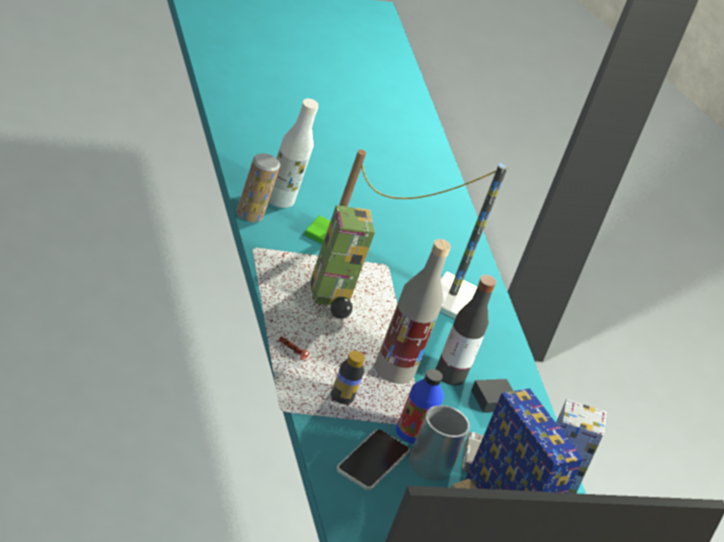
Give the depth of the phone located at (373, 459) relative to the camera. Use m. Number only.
4.46
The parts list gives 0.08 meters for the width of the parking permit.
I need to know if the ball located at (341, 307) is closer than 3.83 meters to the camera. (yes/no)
No.
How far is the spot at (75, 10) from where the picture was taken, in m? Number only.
6.95
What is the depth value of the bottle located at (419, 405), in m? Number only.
4.48
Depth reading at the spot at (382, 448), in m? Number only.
4.49
